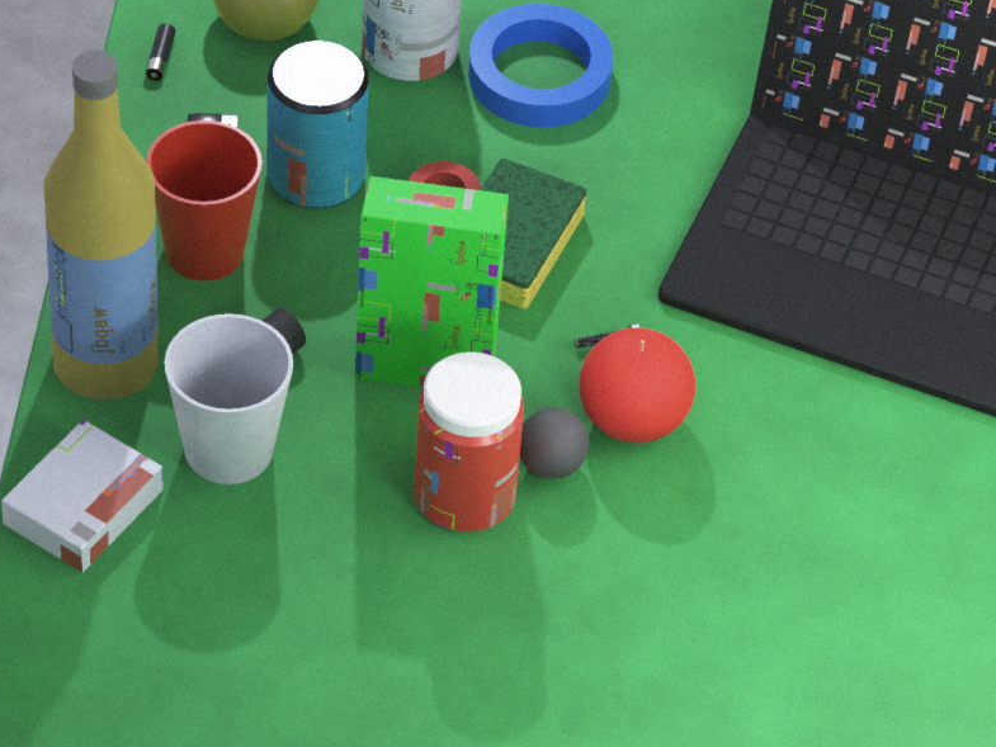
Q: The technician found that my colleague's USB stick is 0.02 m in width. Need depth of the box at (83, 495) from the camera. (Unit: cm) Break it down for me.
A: True size ~ 9.6 cm
Opposite edges: (36, 541), (130, 447)
Size in pixels = sqrt((130 - 36)**2 + (541 - 447)**2) = 133 px
Focal length ~ 3810 px
Depth = focal length * true size / size in pixels = 3810 * 9.6 / 133 = 275.0 cm
